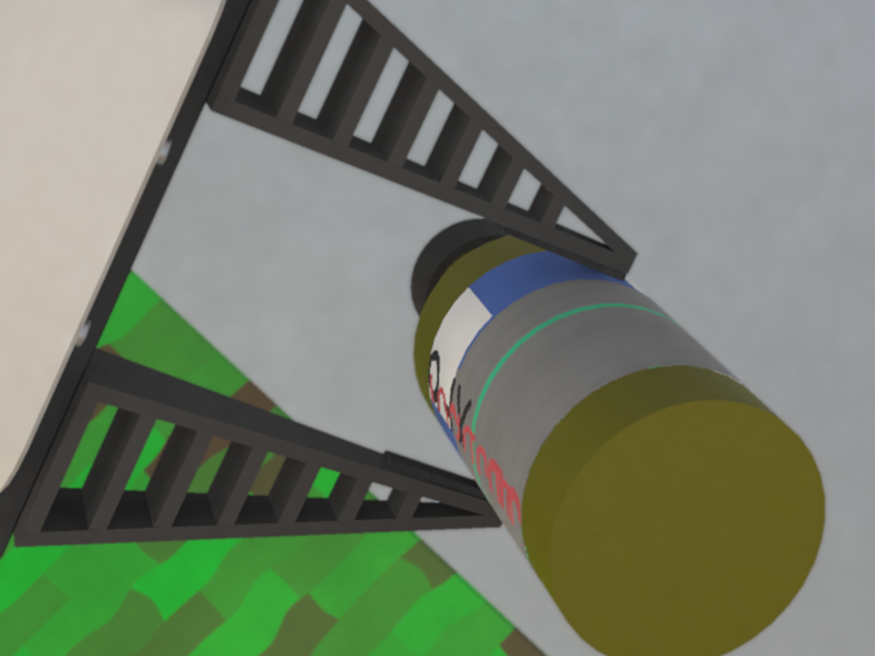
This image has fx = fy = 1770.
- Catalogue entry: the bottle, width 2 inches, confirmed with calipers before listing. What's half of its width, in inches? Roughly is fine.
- 1 inch
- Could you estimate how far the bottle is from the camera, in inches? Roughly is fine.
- 12 inches
